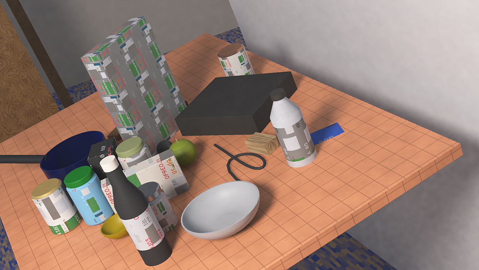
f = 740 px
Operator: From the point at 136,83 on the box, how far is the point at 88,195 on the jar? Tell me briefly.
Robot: That's roughly 0.33 m.
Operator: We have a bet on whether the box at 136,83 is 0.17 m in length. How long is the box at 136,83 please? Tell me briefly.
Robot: Roughly 0.3 m at its longest.
